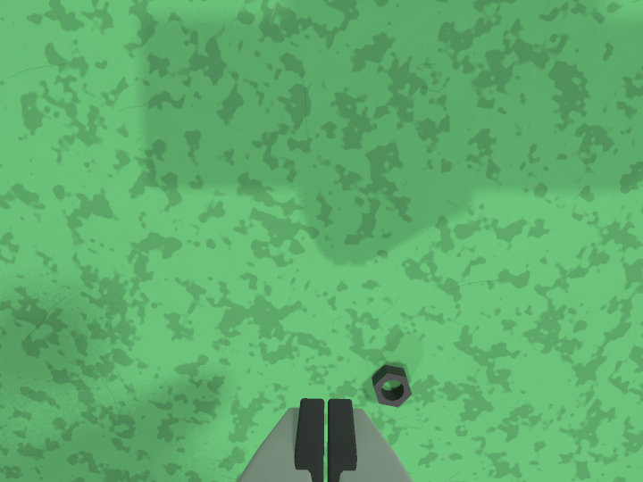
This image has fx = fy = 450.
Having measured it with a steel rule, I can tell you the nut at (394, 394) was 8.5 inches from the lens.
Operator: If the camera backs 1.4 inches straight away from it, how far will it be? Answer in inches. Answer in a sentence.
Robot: That comes to 9.9 inches.
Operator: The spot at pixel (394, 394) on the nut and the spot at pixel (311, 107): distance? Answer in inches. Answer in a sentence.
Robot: Between the spot at pixel (394, 394) on the nut and the spot at pixel (311, 107), the distance is 5.5 inches.
